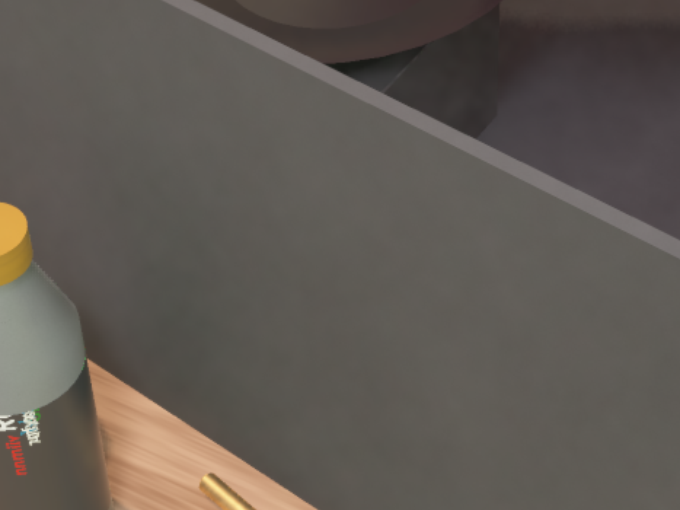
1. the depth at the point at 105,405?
It's 776mm away.
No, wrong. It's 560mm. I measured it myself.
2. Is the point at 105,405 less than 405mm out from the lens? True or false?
false
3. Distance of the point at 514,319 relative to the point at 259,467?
Straight line: 145mm.
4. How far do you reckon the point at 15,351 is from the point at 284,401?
It comes to 83mm.
